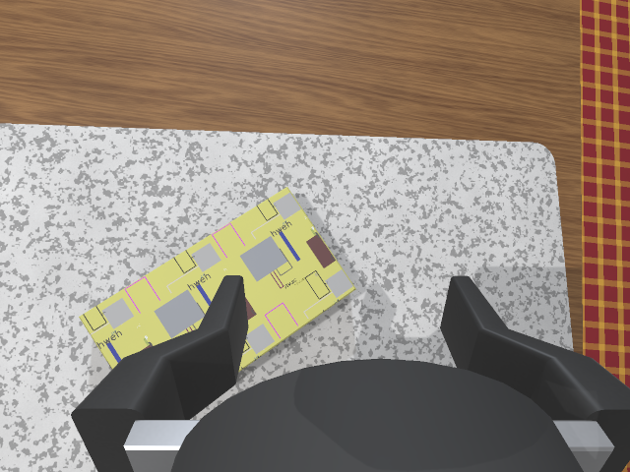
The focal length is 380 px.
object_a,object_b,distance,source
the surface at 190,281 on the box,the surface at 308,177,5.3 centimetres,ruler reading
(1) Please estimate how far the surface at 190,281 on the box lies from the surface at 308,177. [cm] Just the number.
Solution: 5.3
